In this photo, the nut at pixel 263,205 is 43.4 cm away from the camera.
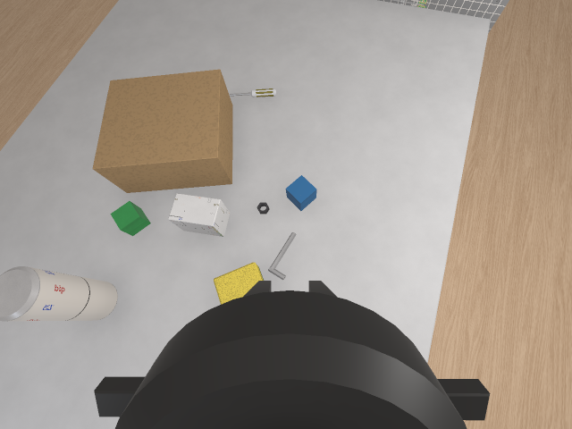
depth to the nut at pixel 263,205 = 43.4 cm.
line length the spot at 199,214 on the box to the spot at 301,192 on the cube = 14.4 cm.
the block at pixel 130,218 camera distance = 41.1 cm.
